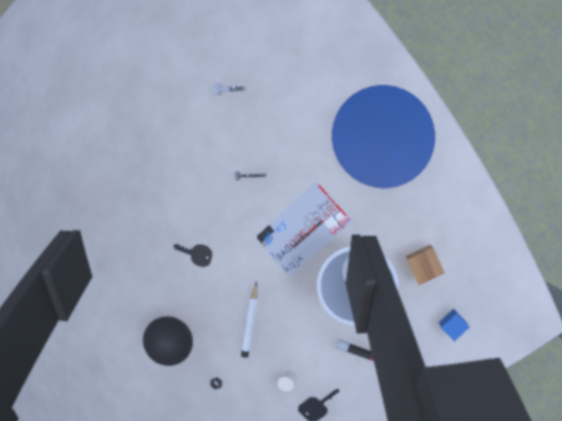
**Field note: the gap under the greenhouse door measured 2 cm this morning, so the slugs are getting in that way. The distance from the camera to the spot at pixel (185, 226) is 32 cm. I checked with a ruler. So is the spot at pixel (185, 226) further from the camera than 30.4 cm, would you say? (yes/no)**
yes

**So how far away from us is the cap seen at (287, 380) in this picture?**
roughly 28.7 cm

